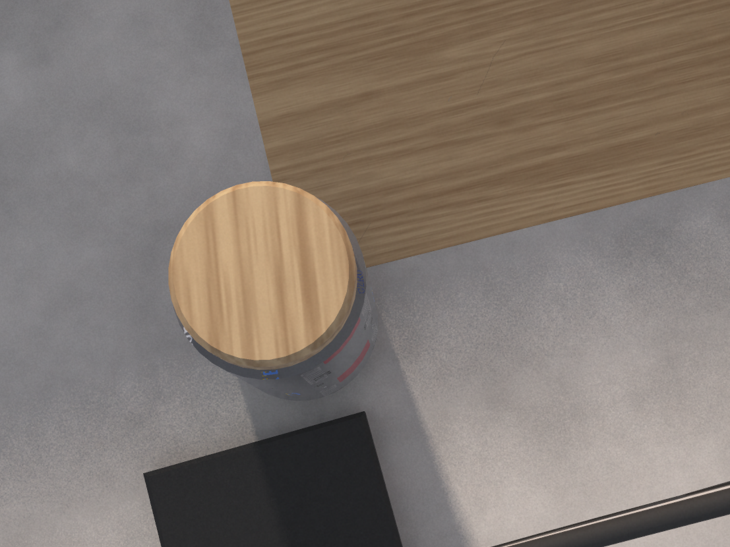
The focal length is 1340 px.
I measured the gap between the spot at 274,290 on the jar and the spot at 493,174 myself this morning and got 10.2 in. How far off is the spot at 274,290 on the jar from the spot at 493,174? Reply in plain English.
Straight line: 10.2 in.
